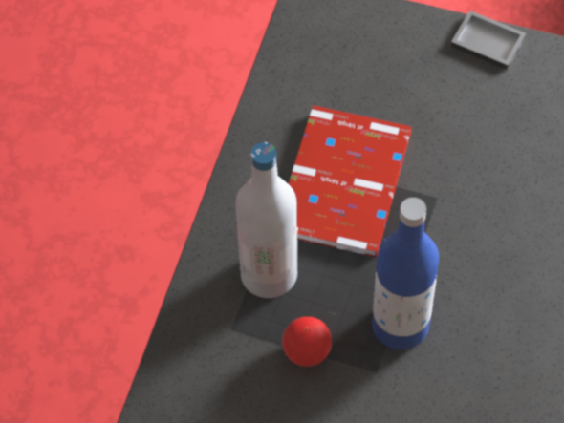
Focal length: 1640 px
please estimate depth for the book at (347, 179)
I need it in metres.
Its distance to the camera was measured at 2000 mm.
2
